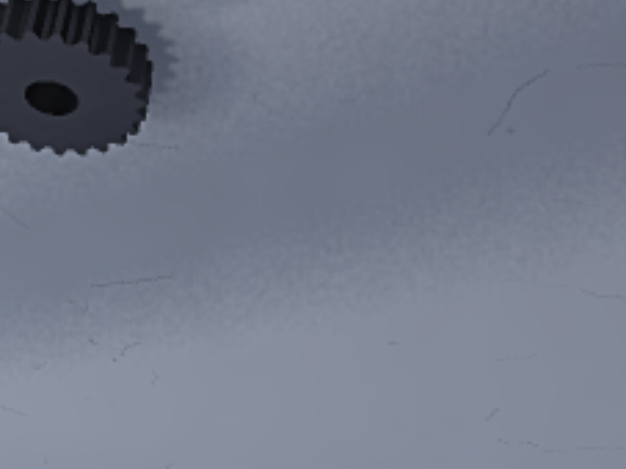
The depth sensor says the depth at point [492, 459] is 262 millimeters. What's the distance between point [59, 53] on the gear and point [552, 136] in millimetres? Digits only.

71

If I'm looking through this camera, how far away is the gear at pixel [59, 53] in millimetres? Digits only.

130

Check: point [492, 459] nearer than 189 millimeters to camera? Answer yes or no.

no

